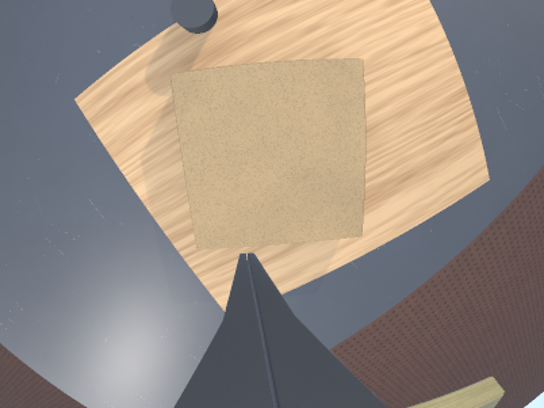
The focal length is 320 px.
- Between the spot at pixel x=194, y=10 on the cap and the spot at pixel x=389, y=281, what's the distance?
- Approx. 28.6 centimetres.
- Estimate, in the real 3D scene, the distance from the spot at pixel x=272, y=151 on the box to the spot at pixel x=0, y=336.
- Approx. 45.7 centimetres.
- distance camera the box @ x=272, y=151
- Approx. 20.5 centimetres.
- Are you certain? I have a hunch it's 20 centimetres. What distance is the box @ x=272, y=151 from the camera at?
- Approx. 20.5 centimetres.
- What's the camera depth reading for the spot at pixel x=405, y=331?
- Approx. 163 centimetres.
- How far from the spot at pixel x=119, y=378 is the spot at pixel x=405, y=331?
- Approx. 168.9 centimetres.
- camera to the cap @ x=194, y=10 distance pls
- Approx. 17.4 centimetres.
